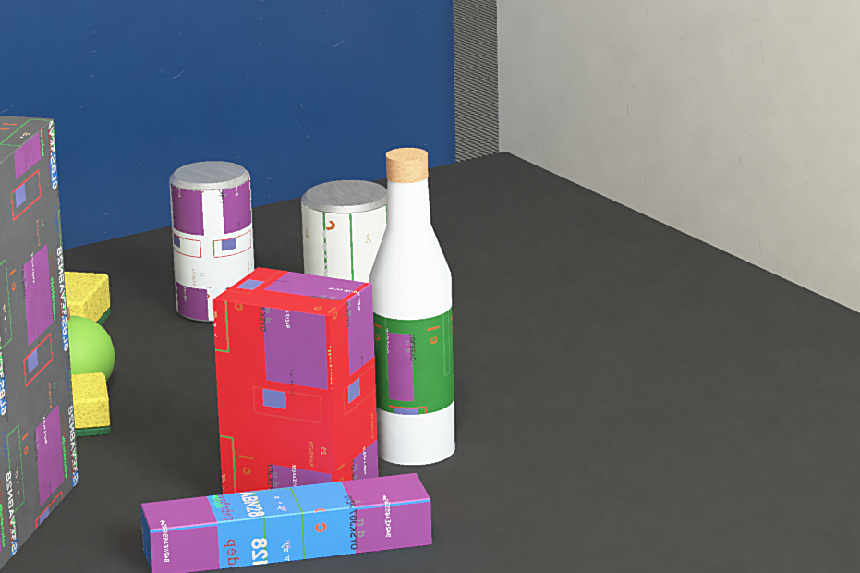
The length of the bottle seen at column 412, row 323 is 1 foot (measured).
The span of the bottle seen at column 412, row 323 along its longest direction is 1 foot.
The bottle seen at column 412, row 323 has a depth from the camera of 10.2 feet.
